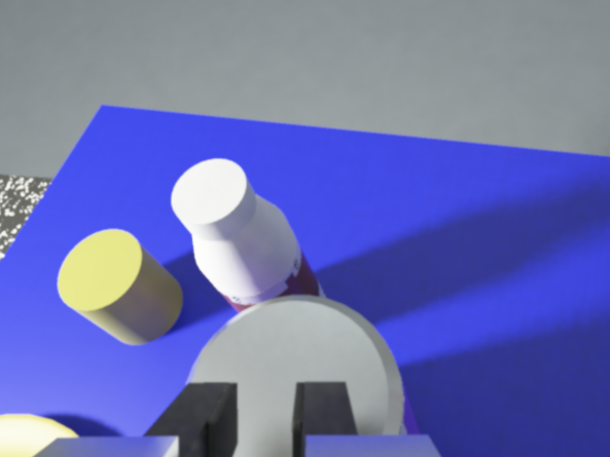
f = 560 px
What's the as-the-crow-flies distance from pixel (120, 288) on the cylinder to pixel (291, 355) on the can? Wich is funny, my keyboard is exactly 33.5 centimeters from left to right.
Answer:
~13.9 centimeters
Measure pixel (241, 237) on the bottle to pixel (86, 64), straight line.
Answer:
My estimate is 204.1 centimeters.
